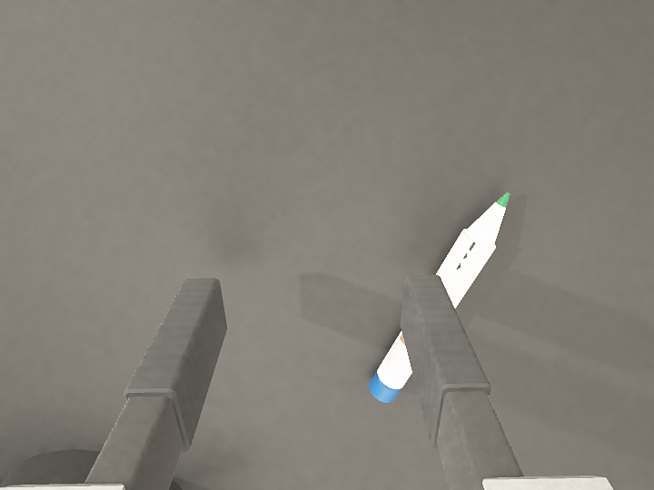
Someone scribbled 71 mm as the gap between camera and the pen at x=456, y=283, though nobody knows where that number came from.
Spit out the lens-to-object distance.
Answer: I'd say 124 mm.
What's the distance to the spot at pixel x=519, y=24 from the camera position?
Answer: Its depth is about 100 mm.
